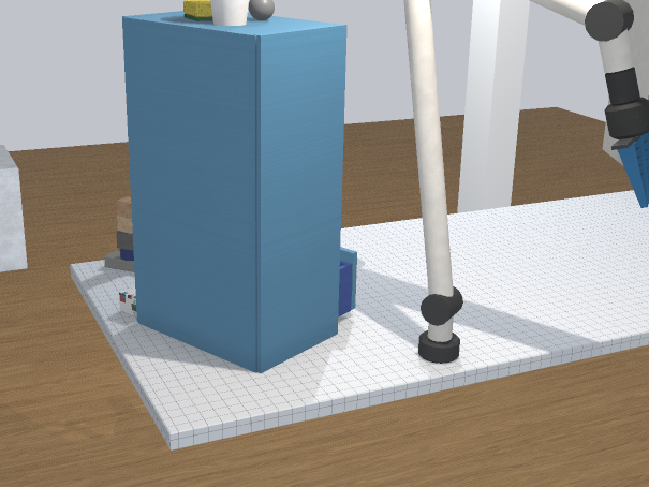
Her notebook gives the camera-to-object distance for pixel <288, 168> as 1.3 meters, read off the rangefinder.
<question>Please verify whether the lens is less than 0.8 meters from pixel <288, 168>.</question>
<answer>No</answer>
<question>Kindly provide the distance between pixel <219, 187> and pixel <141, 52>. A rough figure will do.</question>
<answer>0.2 meters</answer>
